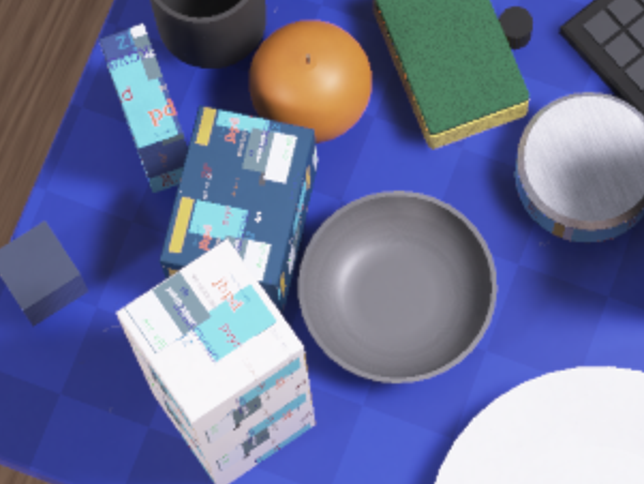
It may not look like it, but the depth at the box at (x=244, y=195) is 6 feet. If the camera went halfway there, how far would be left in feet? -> 3 feet.
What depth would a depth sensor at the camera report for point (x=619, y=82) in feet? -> Approx. 6 feet.
